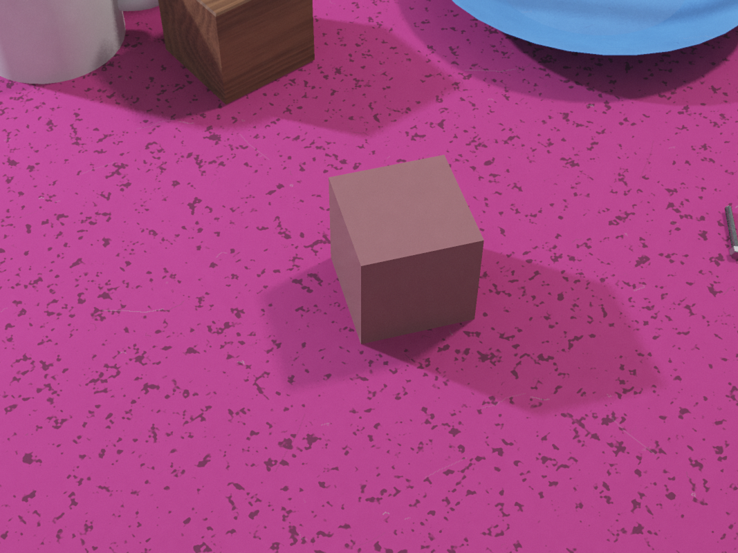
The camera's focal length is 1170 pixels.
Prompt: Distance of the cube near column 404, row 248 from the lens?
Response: It's roughly 430 mm from the lens.

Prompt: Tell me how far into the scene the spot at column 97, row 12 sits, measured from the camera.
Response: 549 mm, roughly.

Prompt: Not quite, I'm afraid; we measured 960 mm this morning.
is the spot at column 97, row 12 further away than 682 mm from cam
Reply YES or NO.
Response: YES

